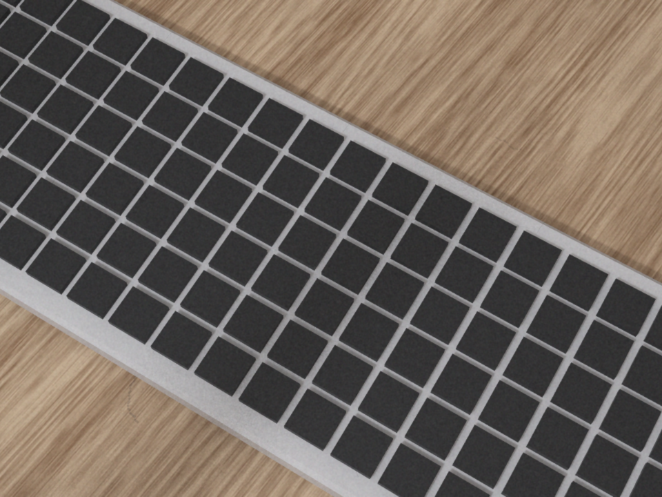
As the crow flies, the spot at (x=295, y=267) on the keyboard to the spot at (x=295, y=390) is 4.7 centimetres.
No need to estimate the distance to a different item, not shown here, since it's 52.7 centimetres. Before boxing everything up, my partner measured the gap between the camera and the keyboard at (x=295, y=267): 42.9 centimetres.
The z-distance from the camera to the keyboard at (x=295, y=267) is 42.9 centimetres.
